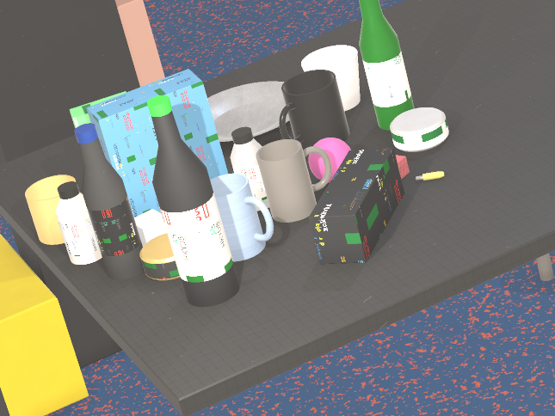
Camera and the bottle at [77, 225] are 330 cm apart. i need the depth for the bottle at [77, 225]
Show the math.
Depth = 330.0 cm (as stated)
So the depth is 330.0 cm.
